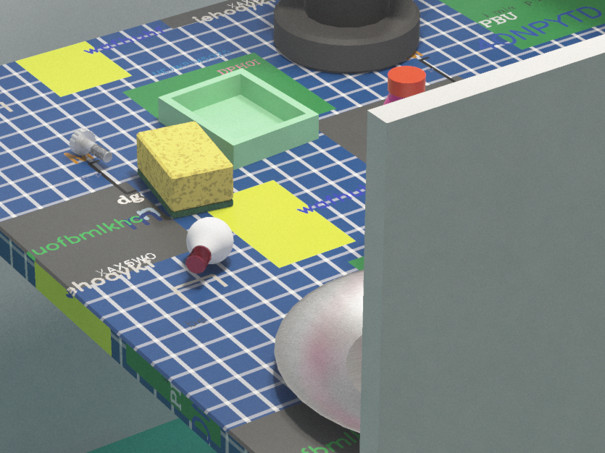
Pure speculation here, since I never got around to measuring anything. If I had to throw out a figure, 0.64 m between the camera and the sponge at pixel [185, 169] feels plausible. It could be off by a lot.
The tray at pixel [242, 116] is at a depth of 2.25 m.
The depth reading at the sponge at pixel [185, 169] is 2.09 m.
